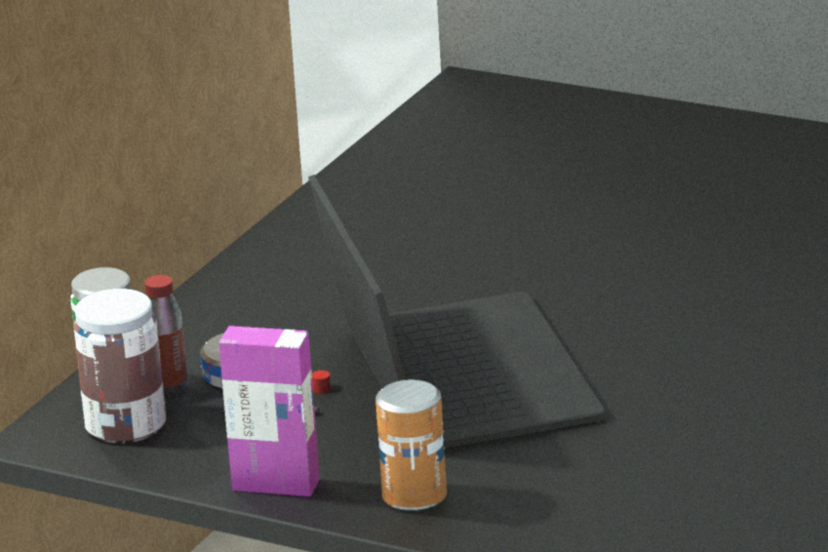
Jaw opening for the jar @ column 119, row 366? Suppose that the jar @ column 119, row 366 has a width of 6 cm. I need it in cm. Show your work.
Real size ~ 6.0 cm (from the question)
There's nothing to calculate: the width is 6.0 cm.
